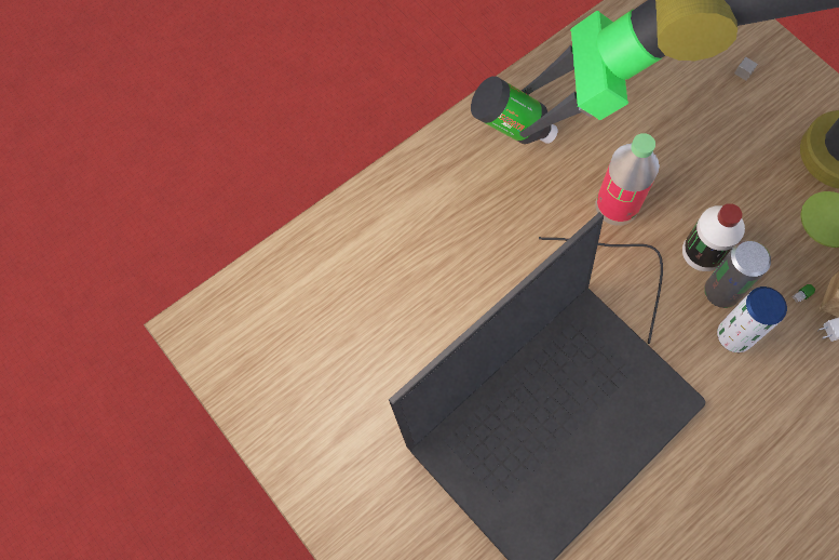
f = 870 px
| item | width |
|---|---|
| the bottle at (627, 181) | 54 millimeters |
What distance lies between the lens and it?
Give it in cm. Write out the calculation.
True size ≈ 5.4 cm (from the question)
Endpoints: (608, 169), (649, 189)
Size in the image = sqrt((649 - 608)^2 + (189 - 169)^2) = 46 px
Depth = focal length * true size / size in the image = 870 * 5.4 / 46 = 102.1 cm
